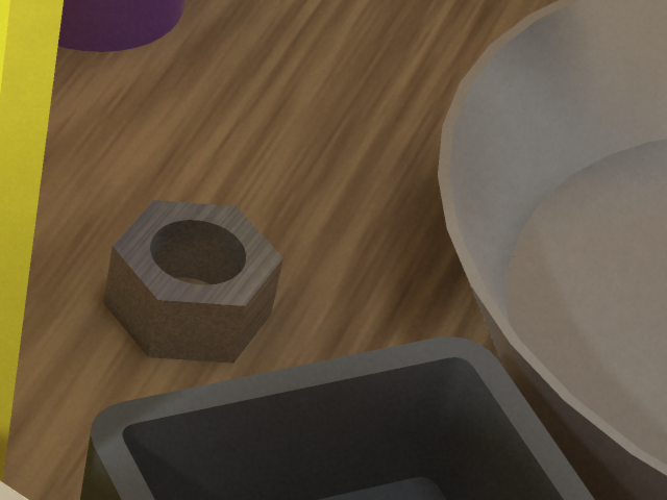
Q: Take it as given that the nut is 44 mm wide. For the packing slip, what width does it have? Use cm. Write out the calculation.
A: Real size ≈ 4.4 cm (as stated)
No estimate is needed, so the answer is 4.4 cm.
